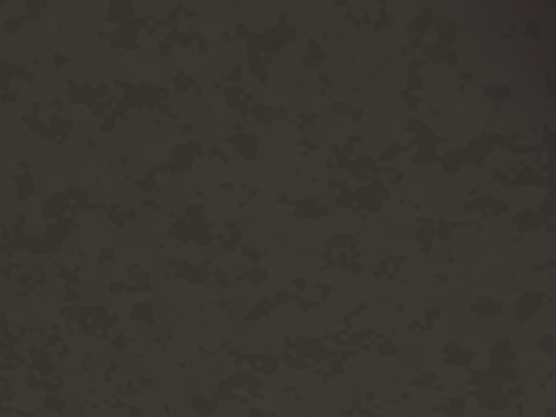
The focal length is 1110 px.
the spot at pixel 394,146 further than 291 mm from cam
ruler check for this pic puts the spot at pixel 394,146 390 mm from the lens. yep
